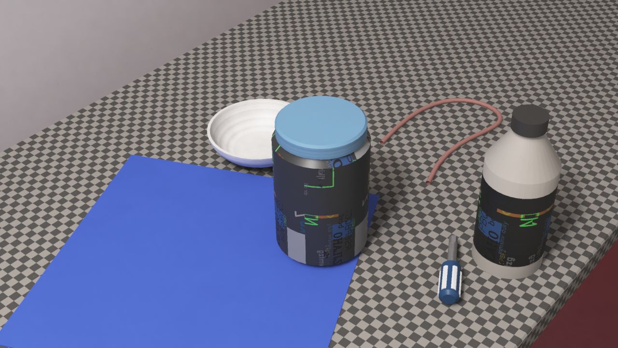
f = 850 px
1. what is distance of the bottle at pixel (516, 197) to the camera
71.7 cm
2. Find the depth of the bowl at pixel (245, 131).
95.3 cm
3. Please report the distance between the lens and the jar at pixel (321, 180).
71.9 cm
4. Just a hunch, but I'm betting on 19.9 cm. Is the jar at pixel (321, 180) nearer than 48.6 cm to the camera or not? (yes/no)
no
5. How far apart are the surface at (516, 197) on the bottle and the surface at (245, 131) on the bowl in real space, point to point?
34.6 cm
